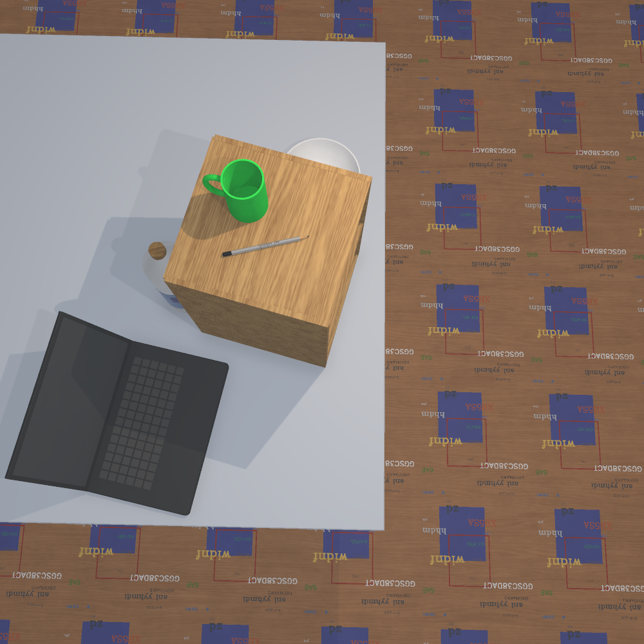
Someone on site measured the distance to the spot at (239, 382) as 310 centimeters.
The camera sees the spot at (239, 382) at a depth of 310 centimeters.
